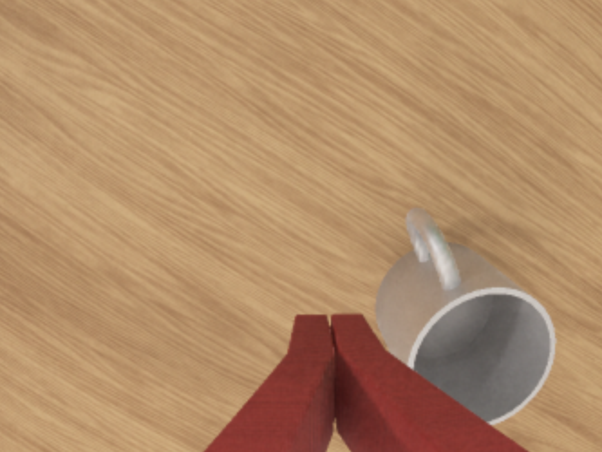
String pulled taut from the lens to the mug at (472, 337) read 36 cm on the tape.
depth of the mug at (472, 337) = 36 cm.
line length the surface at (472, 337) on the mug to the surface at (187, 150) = 21.8 cm.
